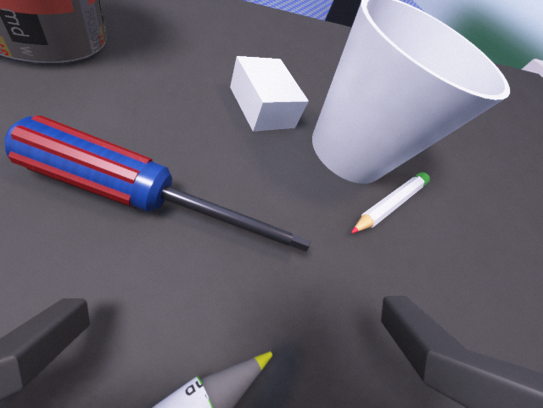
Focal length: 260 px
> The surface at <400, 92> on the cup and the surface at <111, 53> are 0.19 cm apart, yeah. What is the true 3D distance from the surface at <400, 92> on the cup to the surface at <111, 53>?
About 0.19 m, going by the photo. Is 0.19 cm a typo?
